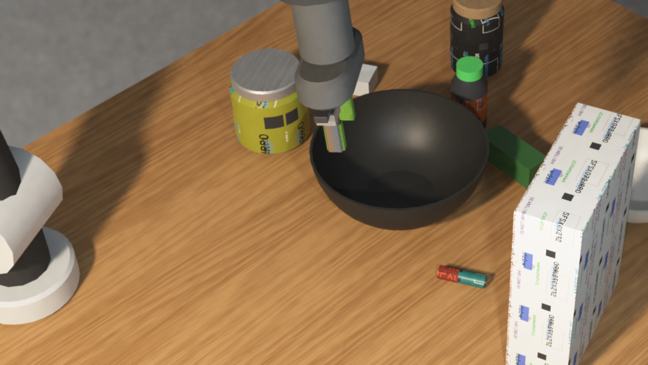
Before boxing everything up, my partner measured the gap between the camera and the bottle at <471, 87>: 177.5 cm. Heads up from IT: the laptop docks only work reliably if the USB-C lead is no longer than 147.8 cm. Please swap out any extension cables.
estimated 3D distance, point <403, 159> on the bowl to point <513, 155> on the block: 15.7 cm
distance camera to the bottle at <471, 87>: 177.5 cm
